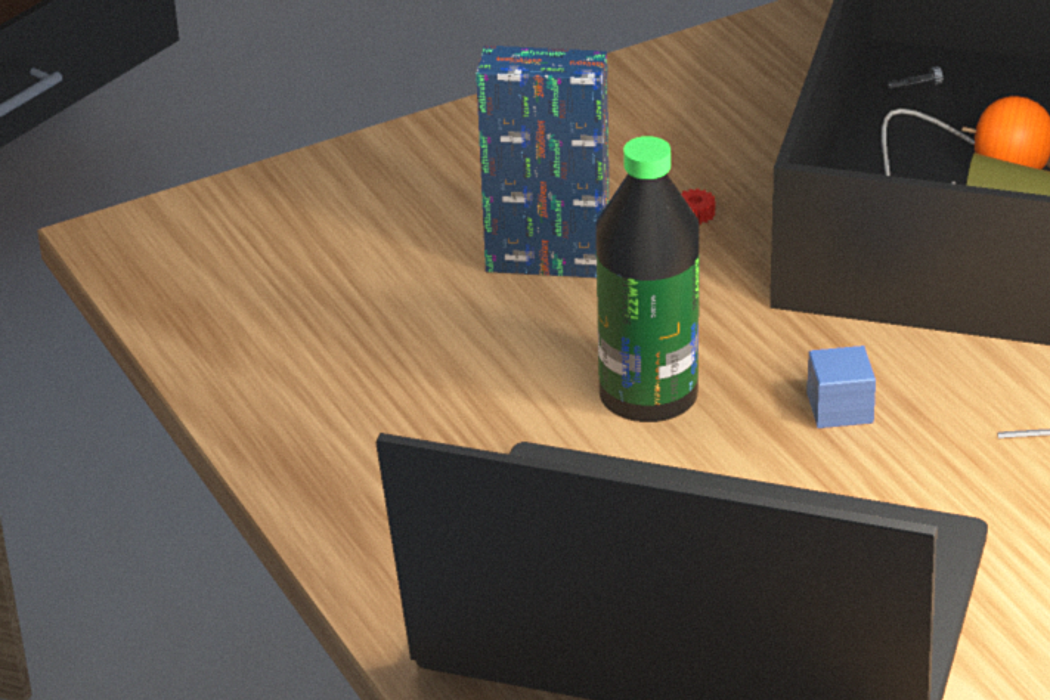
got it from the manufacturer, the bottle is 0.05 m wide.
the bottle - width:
0.05 m
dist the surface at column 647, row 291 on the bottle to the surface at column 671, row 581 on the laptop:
0.23 m
